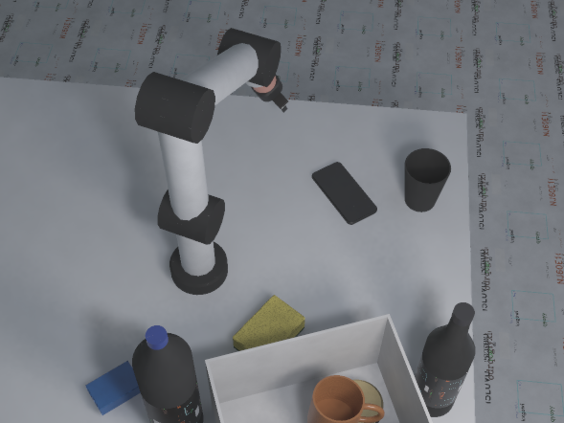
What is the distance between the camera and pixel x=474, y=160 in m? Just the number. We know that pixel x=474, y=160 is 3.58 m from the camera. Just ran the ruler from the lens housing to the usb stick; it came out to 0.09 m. 3.58
